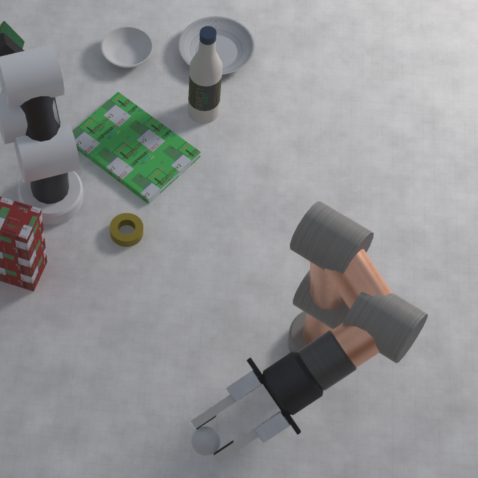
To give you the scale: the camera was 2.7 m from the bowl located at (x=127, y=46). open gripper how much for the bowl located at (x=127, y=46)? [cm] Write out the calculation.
Distance from the camera ≈ 270.0 cm (from the question)
Edge pixels: (101, 47), (153, 47)
Size in pixels = 153 - 101 = 52 px
Focal length ≈ 1360 px
Physical size = distance from the camera × size in pixels / focal length = 270.0 × 52 / 1360 = 10.3 cm
